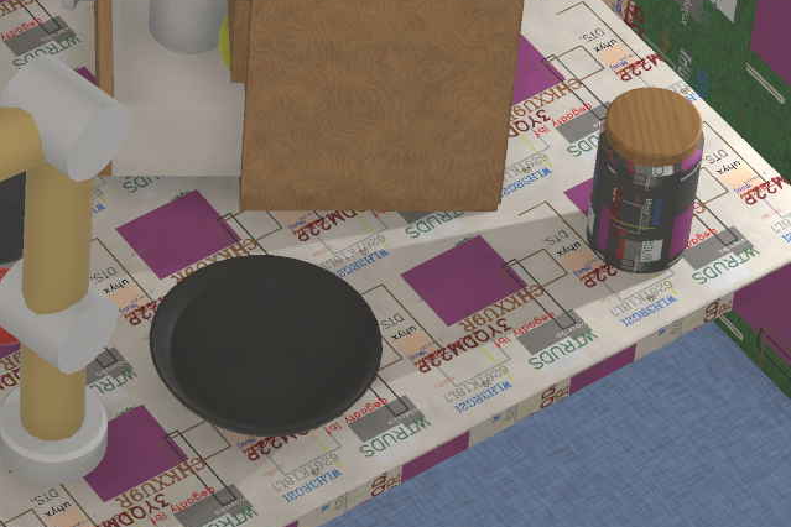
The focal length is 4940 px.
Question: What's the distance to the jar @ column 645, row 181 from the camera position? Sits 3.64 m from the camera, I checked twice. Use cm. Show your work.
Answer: Depth = 364.0 cm (given)
No estimate is needed, so the answer is 364.0 cm.
